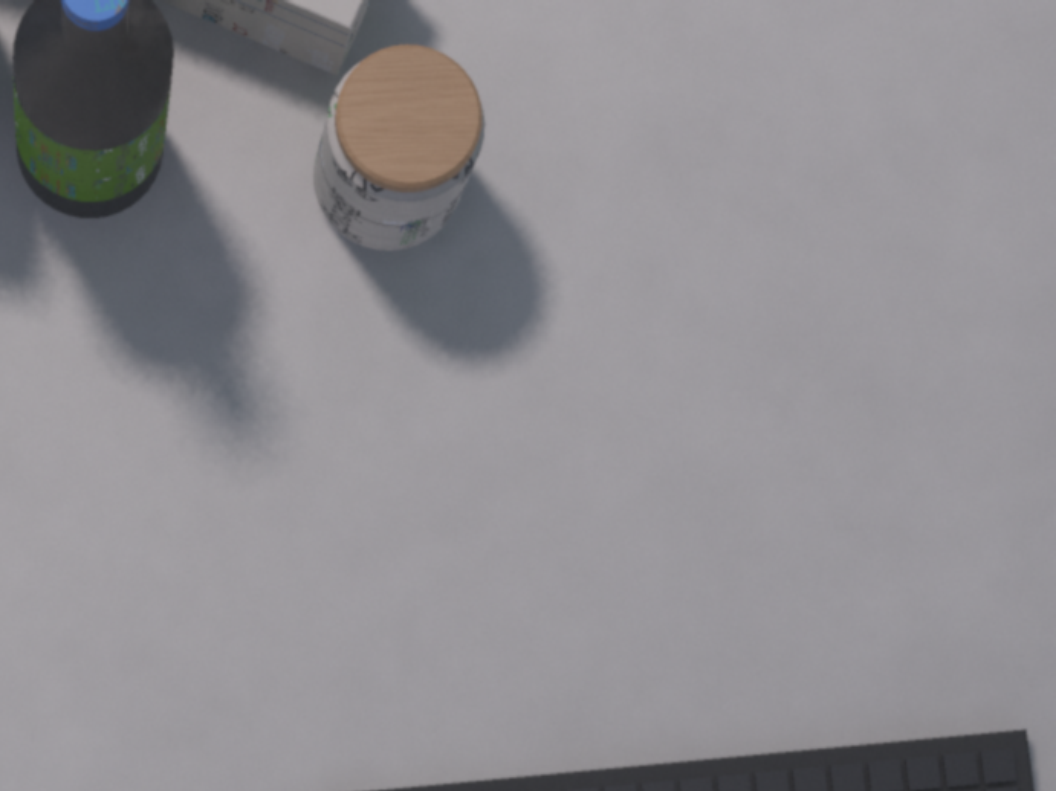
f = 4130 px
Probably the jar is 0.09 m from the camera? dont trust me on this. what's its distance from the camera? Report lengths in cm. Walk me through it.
Physical span ≈ 7.5 cm
Edges: (327, 116), (468, 178)
Apparent span = √((468 - 327)² + (178 - 116)²) = 154 px
Depth = focal length × physical span / apparent span = 4130 × 7.5 / 154 = 201.1 cm
